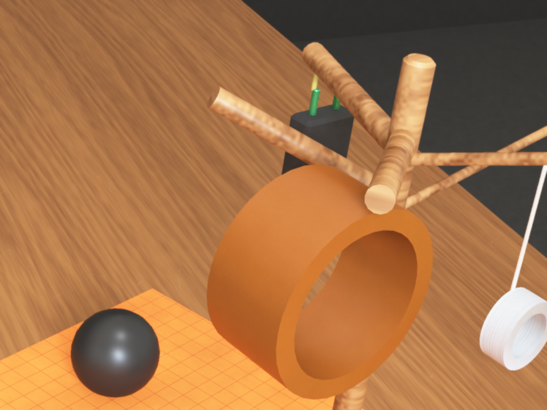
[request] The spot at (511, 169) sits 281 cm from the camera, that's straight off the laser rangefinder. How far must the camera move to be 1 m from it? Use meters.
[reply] That comes to 1.81 m.
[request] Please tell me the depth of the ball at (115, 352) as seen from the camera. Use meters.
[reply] Depth: 0.744 m.
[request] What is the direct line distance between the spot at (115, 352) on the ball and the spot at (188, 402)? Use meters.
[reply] I get 0.065 m.
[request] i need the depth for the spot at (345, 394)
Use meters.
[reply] It's 0.66 m away.
